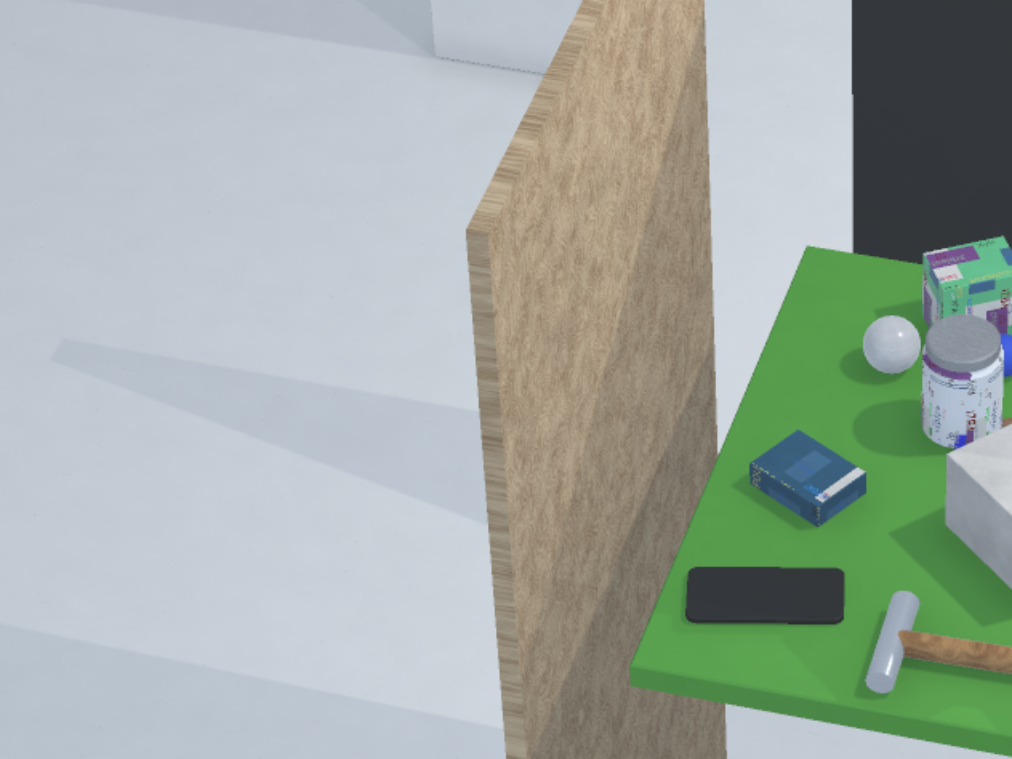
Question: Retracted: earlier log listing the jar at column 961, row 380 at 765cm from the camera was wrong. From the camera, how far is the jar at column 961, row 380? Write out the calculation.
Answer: Actual span ≈ 12.7 cm
Edges: (963, 314), (963, 445)
Apparent span = 445 - 314 = 131 px
Focal length ≈ 4580 px
Distance = focal length * actual span / apparent span = 4580 * 12.7 / 131 = 444.0 cm
